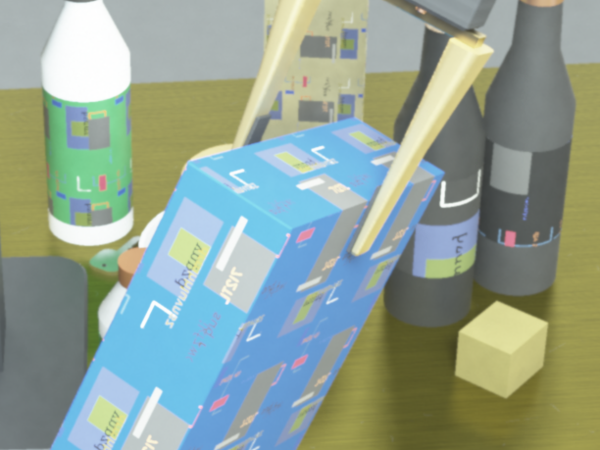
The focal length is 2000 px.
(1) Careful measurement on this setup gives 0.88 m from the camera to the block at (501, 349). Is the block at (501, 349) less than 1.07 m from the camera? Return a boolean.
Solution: True
